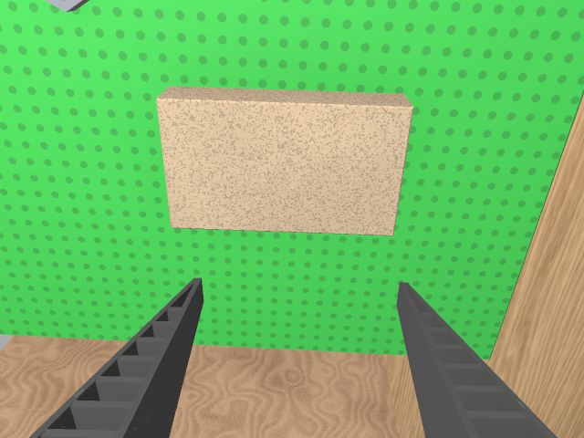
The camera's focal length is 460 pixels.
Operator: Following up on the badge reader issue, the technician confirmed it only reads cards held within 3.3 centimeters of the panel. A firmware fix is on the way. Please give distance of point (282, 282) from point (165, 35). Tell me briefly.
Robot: The straight-line distance between point (282, 282) and point (165, 35) is 15.6 centimeters.
